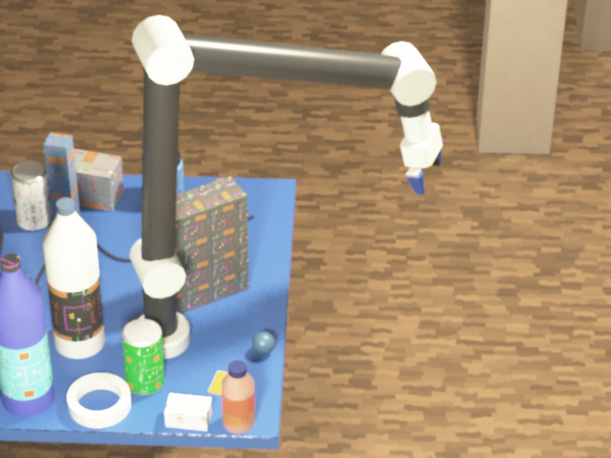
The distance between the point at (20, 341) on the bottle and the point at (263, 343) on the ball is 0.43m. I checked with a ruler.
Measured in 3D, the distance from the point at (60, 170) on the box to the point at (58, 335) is 0.35m.
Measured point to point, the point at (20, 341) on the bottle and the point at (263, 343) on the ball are 0.43m apart.
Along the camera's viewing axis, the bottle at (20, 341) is 2.87m out.
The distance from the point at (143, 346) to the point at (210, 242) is 0.25m.
